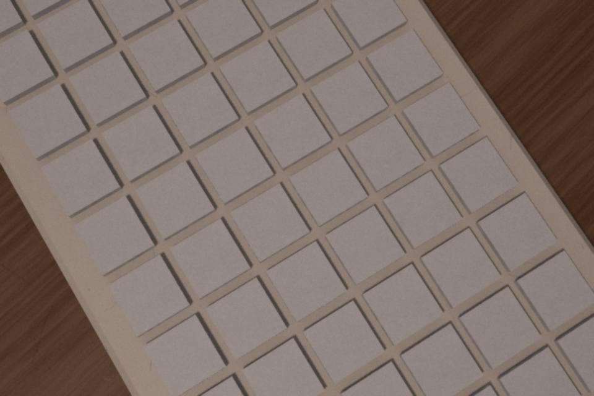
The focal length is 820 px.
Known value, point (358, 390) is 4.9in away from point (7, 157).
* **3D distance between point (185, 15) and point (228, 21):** 0.6in
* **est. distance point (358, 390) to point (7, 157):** 4.9in
